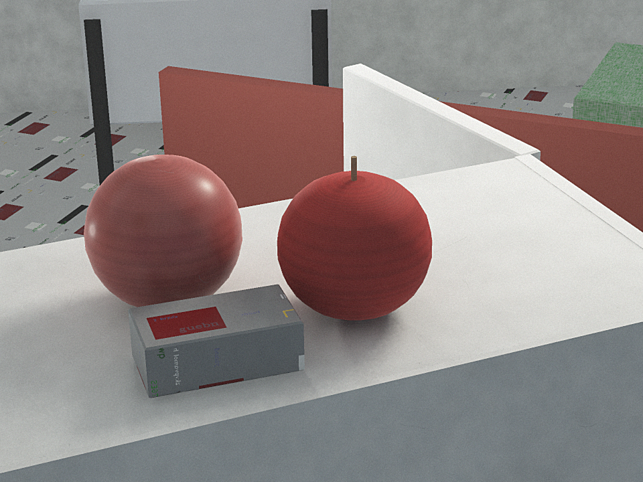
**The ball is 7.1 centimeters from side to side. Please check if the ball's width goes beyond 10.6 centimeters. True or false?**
false

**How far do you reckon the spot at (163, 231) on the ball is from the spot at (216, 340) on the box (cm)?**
5.8

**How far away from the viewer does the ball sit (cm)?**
60.1

